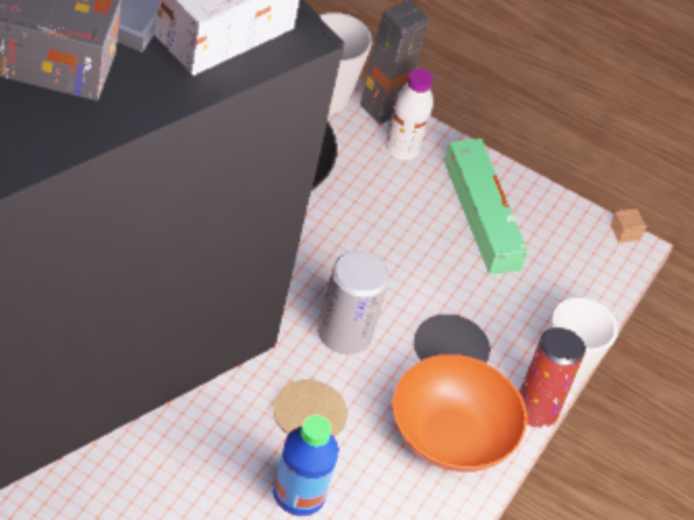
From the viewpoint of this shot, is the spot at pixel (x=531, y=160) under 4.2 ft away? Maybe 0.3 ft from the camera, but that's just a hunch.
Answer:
no
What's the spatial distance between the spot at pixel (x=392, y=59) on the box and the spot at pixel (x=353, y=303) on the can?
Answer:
1.3 ft
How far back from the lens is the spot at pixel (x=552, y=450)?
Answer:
10.5 ft
